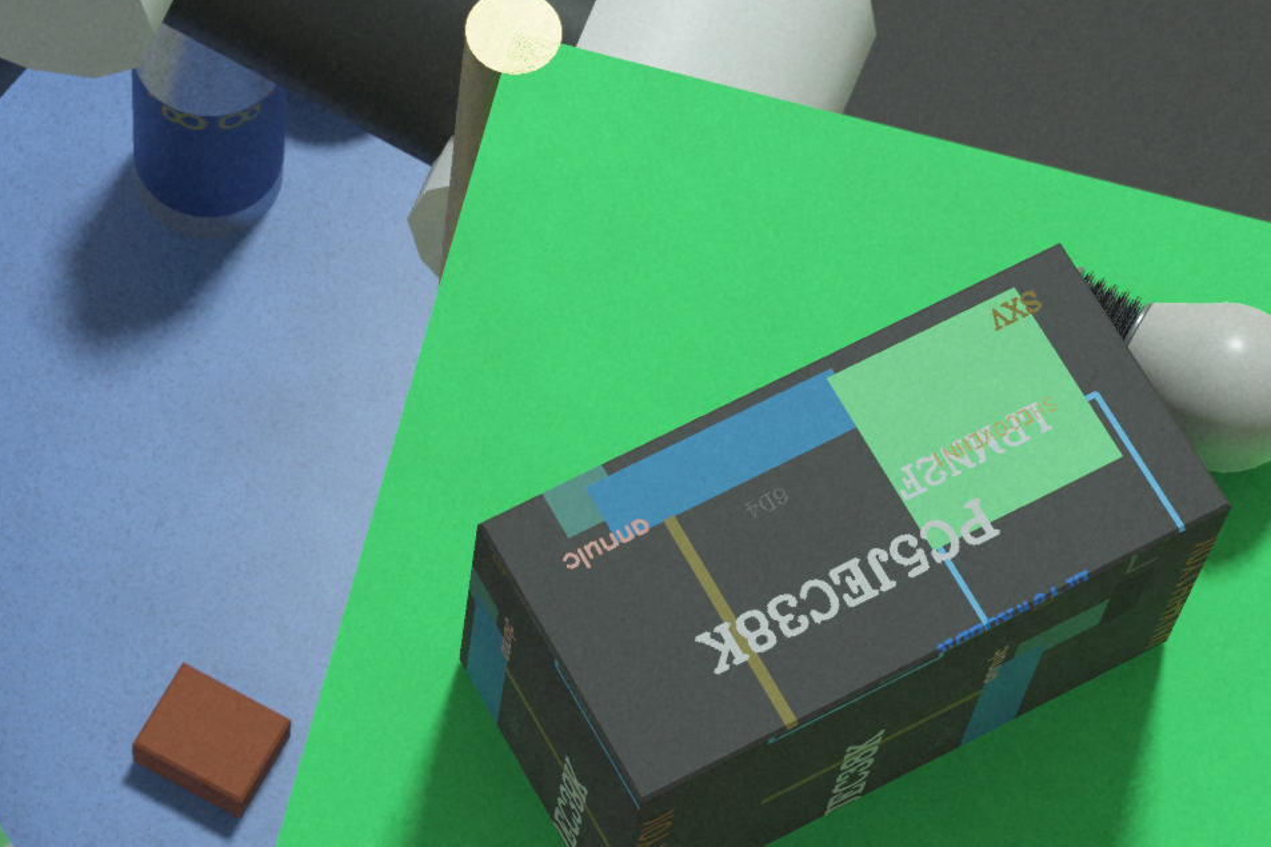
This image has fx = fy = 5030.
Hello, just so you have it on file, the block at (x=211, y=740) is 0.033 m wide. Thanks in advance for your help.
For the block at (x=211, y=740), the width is 0.033 m.
